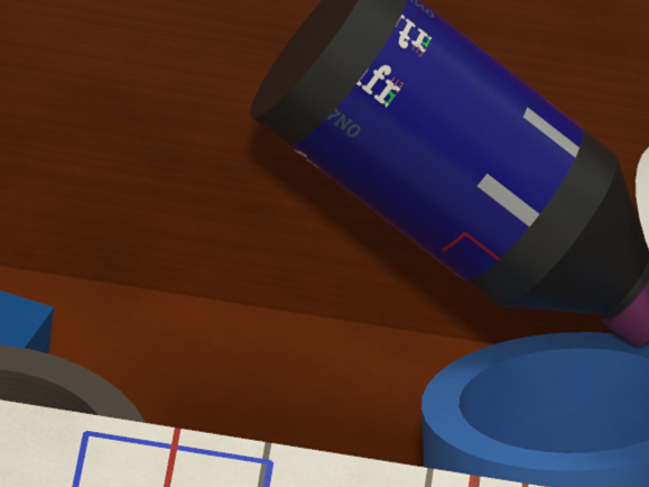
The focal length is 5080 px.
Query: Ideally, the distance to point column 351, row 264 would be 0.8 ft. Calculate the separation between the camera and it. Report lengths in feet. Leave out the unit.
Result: 6
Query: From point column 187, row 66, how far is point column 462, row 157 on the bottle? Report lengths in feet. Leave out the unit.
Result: 0.6
